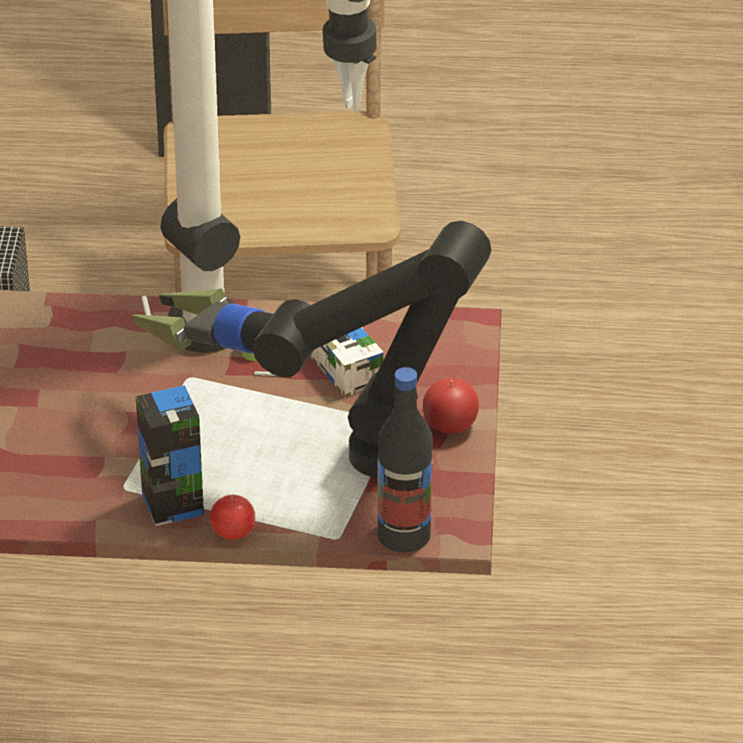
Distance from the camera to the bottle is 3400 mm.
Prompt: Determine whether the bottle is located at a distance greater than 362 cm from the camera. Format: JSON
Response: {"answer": false}

